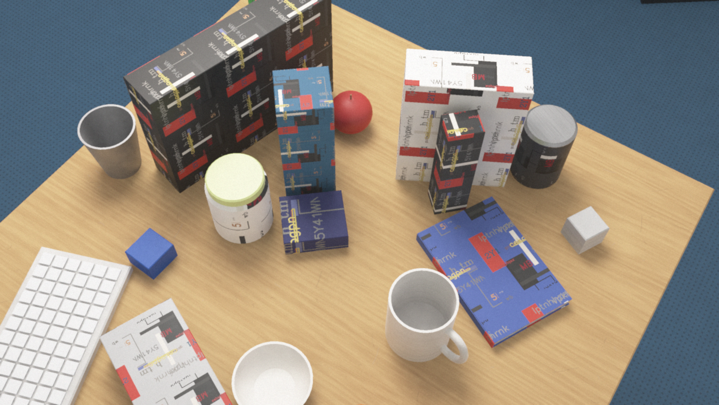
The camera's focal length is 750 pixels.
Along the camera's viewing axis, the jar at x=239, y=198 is 0.957 m out.
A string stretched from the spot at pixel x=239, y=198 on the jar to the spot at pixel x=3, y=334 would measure 0.343 m.
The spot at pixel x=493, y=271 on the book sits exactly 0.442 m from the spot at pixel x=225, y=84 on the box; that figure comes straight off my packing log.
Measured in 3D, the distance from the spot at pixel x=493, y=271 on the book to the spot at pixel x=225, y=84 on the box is 0.442 m.
